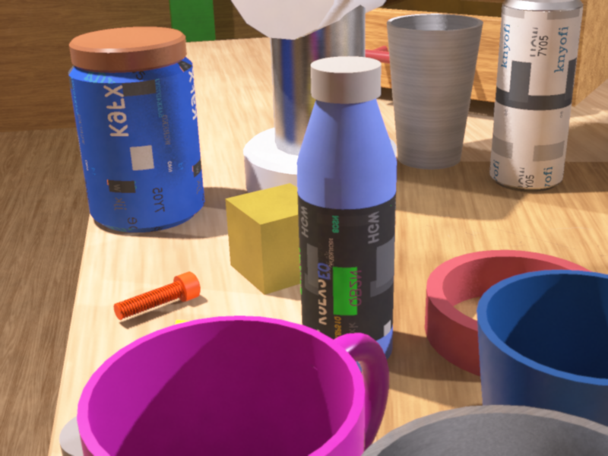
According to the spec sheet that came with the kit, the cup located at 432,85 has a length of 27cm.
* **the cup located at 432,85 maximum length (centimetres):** 27
